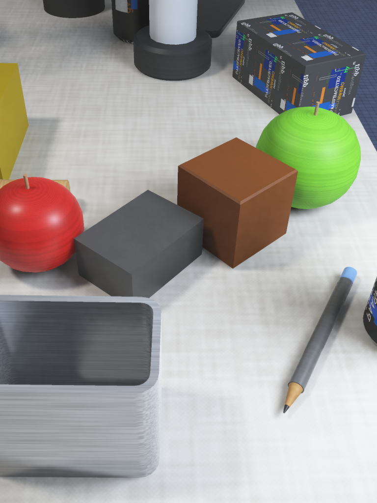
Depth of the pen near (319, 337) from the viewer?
13.5 inches
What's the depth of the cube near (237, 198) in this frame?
14.3 inches
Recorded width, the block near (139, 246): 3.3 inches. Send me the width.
3.3 inches
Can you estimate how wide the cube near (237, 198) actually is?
2.7 inches
